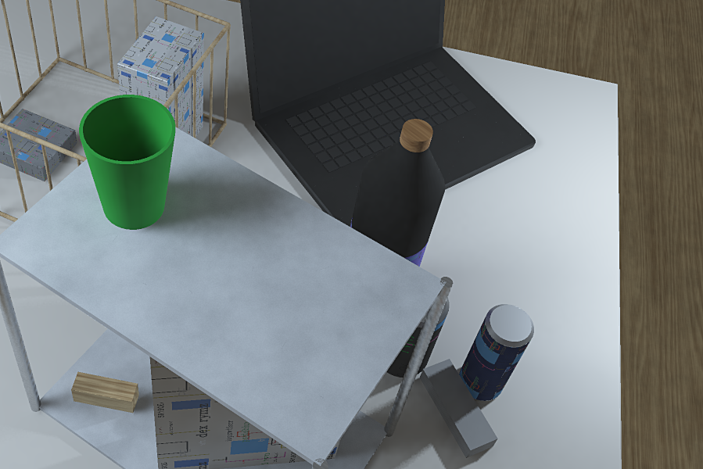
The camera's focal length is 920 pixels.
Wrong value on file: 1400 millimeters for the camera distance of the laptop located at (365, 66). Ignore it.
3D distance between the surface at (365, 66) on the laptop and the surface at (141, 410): 615 millimeters
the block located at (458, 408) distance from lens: 1049 millimeters
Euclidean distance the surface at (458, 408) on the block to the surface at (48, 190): 588 millimeters
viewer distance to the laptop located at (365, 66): 1353 millimeters
